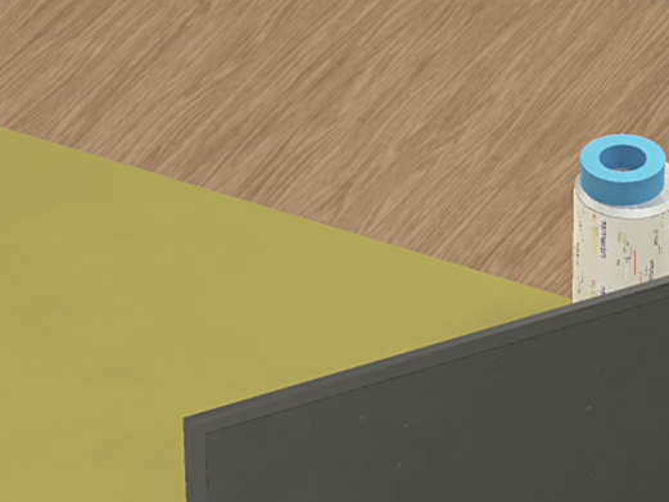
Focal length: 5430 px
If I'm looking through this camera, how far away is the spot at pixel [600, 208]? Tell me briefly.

Depth: 3.57 m.

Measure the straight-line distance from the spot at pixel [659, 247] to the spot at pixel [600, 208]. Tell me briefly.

Around 0.05 m, point to point.

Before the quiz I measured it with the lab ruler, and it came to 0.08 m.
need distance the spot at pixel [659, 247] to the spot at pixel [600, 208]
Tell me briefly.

It comes to 0.08 m.

